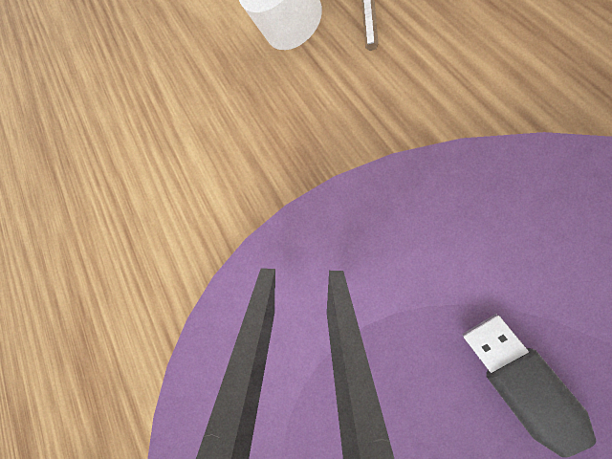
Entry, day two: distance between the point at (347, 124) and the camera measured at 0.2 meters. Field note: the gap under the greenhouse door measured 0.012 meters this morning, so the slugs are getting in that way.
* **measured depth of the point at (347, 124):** 0.2 meters
